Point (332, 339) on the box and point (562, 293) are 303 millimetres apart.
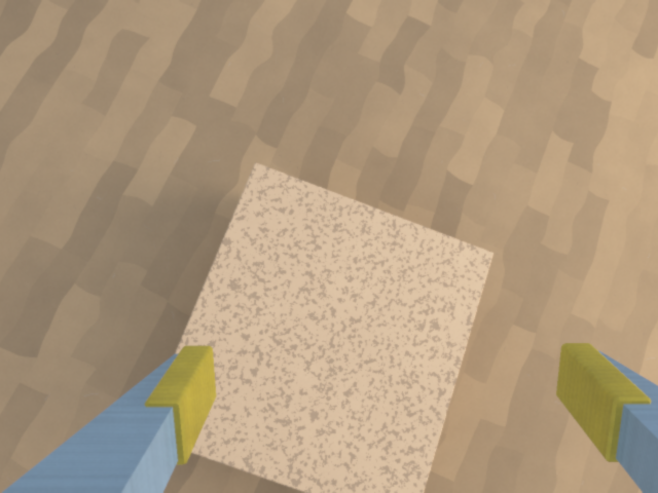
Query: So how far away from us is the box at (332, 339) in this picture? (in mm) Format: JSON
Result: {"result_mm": 431}
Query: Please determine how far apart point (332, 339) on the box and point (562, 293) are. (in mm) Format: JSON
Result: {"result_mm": 303}
